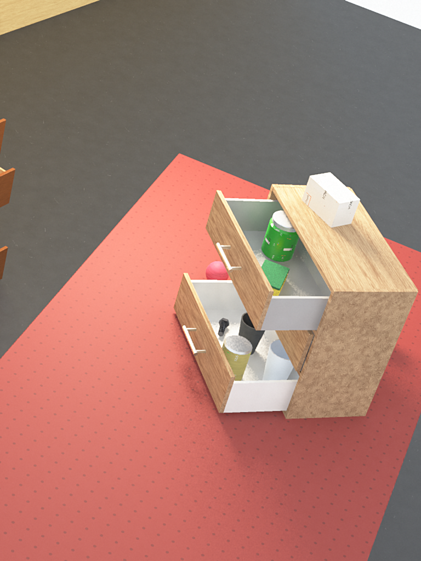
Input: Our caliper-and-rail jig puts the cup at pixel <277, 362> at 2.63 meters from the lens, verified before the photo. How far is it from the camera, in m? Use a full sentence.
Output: Measured from the camera, the cup at pixel <277, 362> is 2.63 meters away.
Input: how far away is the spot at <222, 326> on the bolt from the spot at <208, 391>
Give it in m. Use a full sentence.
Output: A straight line from the spot at <222, 326> on the bolt to the spot at <208, 391> would be 0.19 meters long.
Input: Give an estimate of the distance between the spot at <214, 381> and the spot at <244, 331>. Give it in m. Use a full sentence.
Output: Measured point to point, the spot at <214, 381> and the spot at <244, 331> are 0.16 meters apart.
